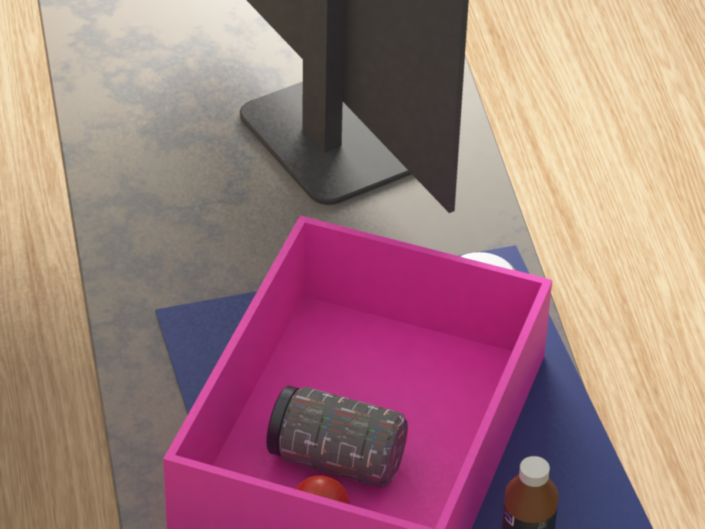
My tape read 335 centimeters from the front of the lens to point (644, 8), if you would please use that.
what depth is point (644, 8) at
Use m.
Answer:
That's 3.35 m.
